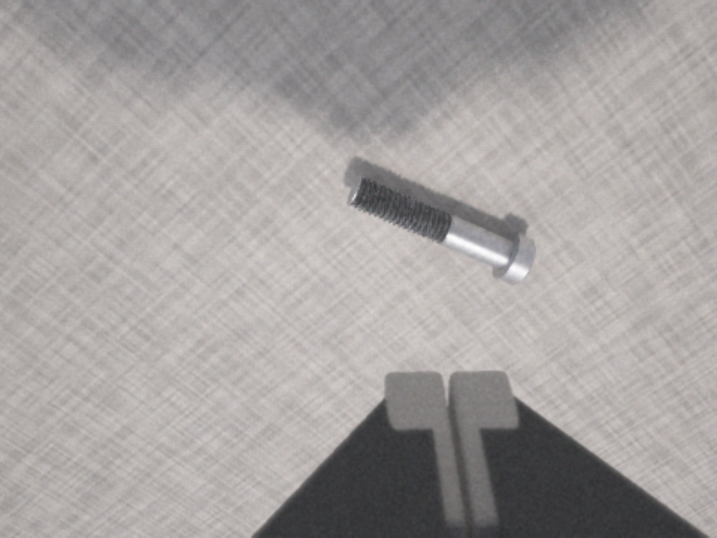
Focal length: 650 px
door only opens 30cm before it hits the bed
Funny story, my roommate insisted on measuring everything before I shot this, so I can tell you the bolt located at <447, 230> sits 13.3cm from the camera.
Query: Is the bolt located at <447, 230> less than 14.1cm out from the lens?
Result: Yes
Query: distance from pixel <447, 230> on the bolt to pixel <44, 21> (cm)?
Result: 8.4cm
